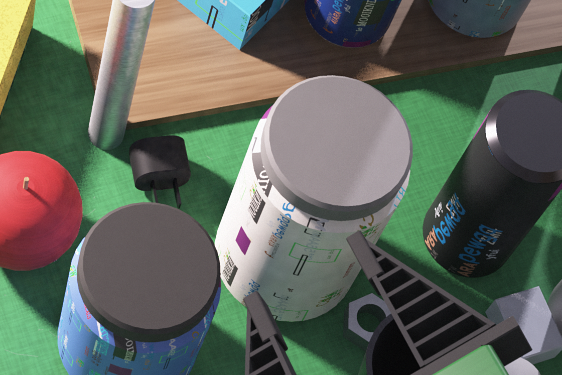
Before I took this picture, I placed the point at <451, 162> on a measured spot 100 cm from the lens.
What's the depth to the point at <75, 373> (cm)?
88.9 cm

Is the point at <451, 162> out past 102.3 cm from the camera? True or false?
false

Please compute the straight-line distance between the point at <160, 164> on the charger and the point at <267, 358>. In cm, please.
30 cm

